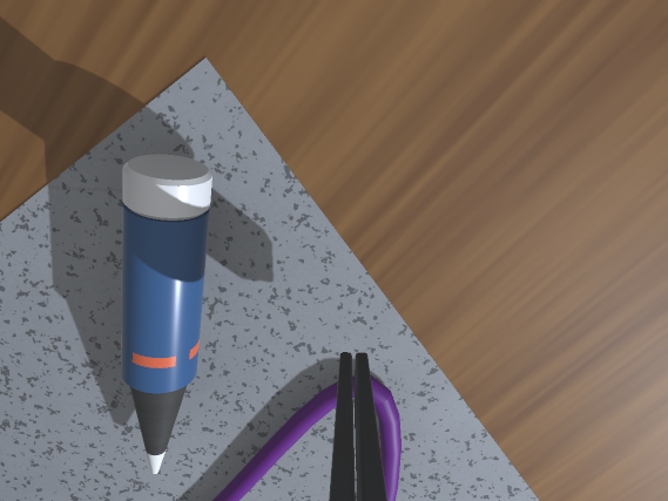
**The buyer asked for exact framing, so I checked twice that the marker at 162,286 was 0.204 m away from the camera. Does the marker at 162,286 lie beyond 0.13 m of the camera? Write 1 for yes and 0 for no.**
1

